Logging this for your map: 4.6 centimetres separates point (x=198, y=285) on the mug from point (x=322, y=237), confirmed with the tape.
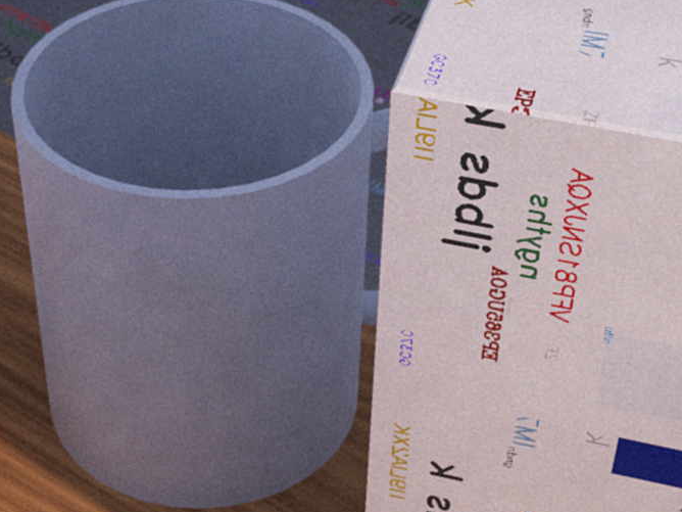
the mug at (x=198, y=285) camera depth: 54 centimetres
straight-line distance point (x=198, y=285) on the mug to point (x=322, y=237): 4.6 centimetres
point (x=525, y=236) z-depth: 41.3 centimetres
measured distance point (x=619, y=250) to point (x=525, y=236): 2.4 centimetres
